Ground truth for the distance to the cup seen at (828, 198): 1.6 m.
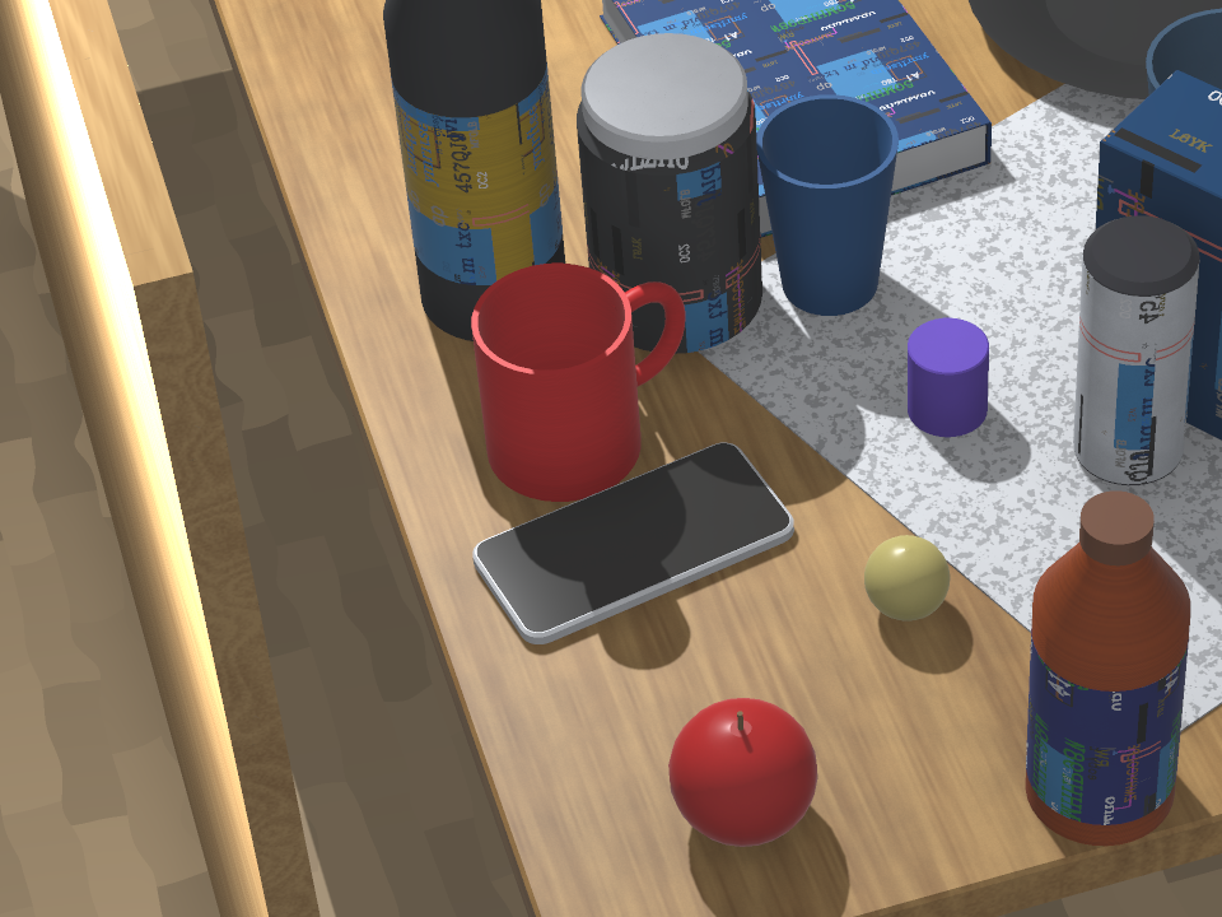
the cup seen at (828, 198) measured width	0.06 m
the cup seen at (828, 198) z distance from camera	1.6 m
